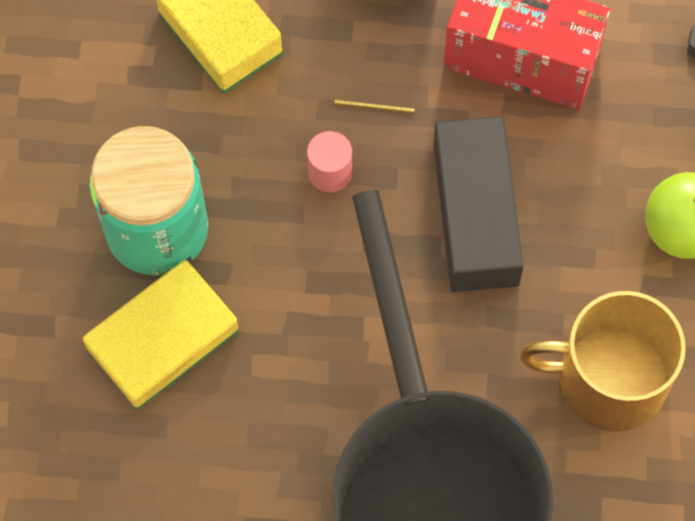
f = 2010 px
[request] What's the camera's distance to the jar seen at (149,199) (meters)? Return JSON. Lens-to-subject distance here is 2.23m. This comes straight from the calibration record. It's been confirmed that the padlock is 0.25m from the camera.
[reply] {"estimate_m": 2.23}
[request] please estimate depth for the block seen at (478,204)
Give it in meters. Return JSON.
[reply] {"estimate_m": 2.34}
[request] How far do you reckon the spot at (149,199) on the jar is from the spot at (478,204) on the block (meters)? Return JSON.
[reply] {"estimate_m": 0.39}
